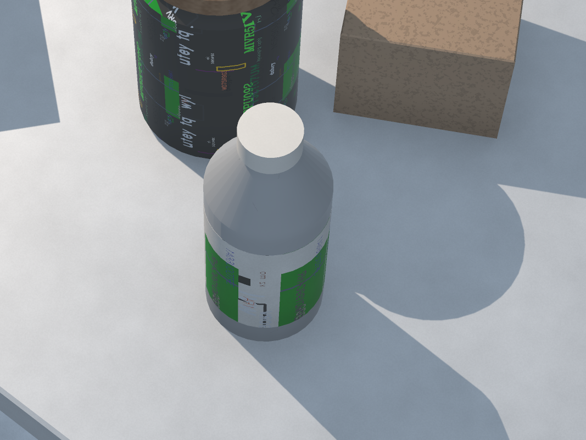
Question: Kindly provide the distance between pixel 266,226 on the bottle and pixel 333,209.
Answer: About 13.6 cm, straight-line.

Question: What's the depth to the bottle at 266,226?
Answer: Close to 76.4 cm.

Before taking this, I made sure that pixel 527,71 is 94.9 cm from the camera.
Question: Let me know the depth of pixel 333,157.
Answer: 91.4 cm from the camera.

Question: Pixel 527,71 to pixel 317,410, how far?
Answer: 24.5 cm

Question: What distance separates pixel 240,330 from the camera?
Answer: That's 84.8 cm.

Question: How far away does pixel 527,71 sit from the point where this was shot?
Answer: You said it's 94.9 cm.

